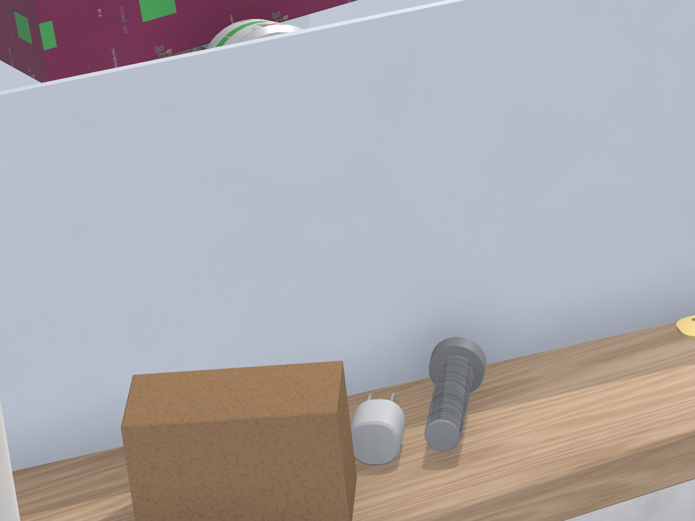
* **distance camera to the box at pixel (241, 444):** 1.88 meters
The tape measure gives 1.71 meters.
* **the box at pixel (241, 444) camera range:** 1.71 meters
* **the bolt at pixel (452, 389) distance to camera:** 1.8 meters
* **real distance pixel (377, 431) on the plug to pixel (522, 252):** 0.14 meters
